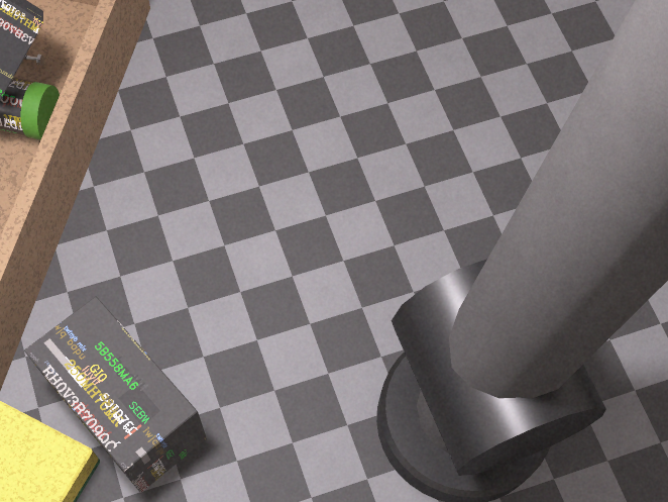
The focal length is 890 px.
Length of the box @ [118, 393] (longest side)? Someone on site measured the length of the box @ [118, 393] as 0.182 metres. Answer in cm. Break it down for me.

Real span = 18.2 cm (as stated)
Answer: 18.2 cm
